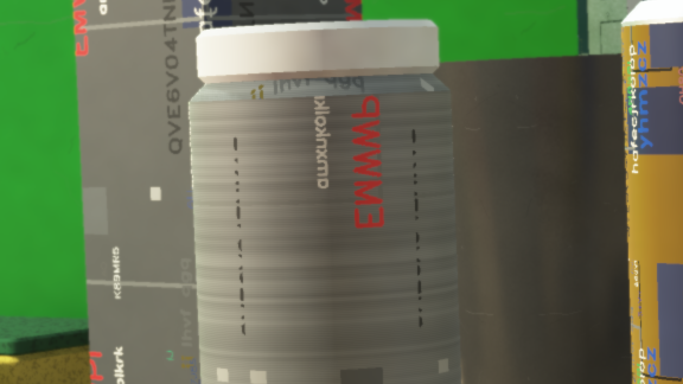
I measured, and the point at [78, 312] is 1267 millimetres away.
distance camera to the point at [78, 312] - 1267 millimetres.
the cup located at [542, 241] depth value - 782 millimetres.
